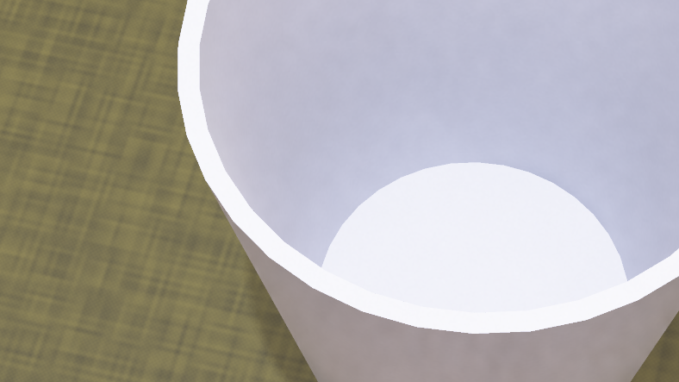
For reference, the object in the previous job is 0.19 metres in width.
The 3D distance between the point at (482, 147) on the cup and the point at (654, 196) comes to 0.04 metres.
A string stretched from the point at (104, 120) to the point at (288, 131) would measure 0.06 metres.
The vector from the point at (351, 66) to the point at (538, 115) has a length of 0.04 metres.
